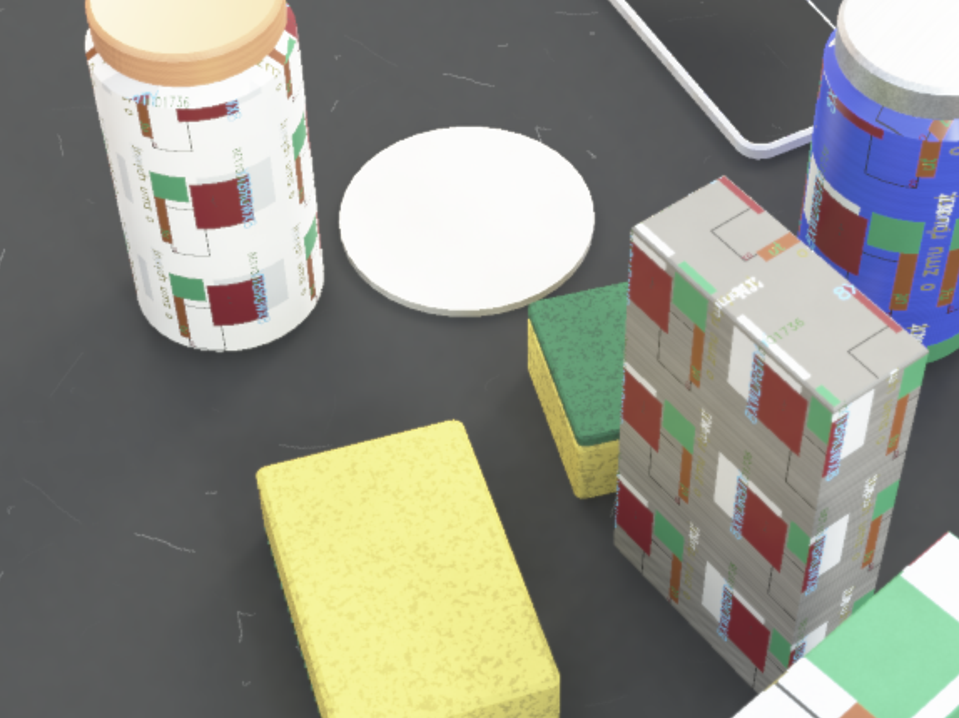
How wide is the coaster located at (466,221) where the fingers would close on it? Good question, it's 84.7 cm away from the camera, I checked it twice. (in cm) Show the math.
Distance ≈ 84.7 cm (given)
Opposite edges: (339, 222), (592, 222)
Apparent span = 592 − 339 = 253 px
Focal length ≈ 2100 px
Physical span = distance × apparent span ÷ focal length = 84.7 × 253 ÷ 2100 = 10.2 cm
